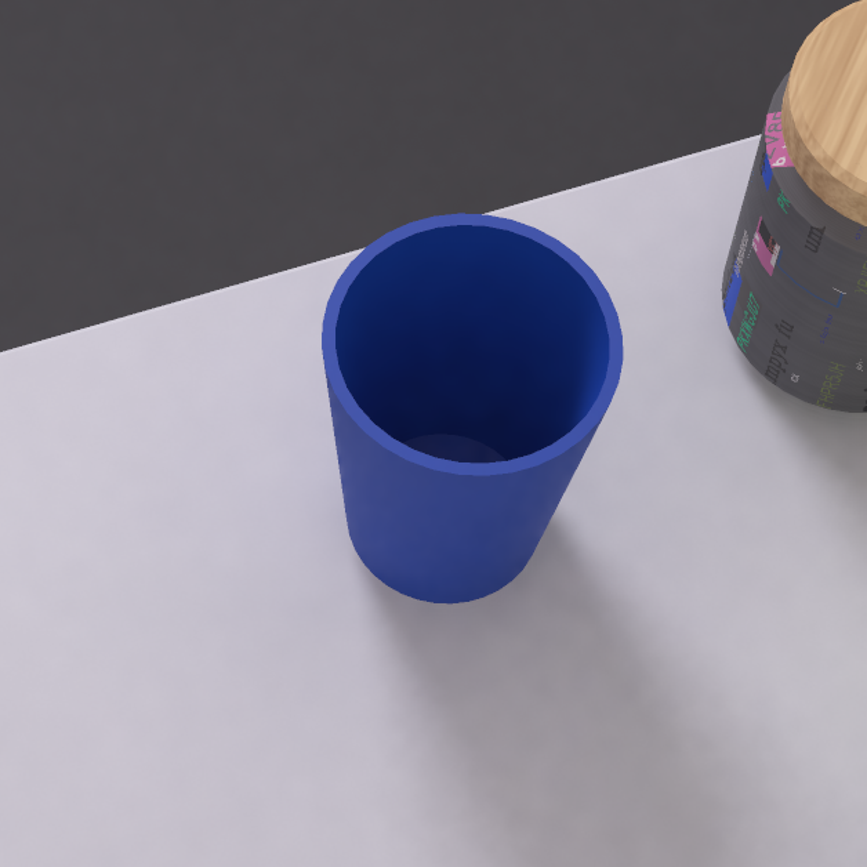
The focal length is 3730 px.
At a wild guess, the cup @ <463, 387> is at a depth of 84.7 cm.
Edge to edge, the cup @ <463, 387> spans 6.2 cm.
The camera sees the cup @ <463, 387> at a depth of 87.8 cm.
